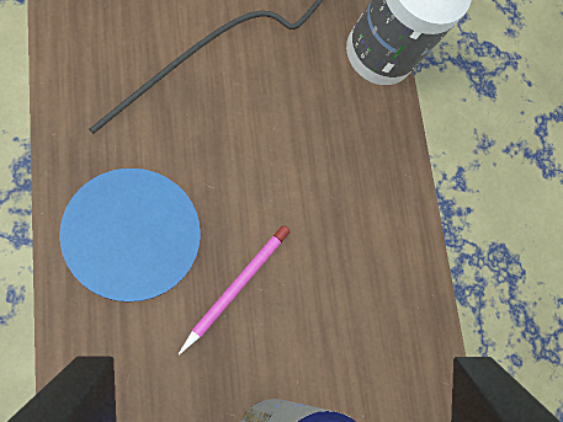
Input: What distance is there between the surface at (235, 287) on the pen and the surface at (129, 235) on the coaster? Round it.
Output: Approx. 9 centimeters
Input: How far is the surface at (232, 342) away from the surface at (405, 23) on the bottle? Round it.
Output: Approx. 26 centimeters
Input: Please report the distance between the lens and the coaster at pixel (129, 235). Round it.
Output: Approx. 43 centimeters
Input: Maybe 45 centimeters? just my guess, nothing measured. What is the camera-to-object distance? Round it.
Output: Approx. 43 centimeters
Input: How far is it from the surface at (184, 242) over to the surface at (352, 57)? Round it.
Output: Approx. 21 centimeters
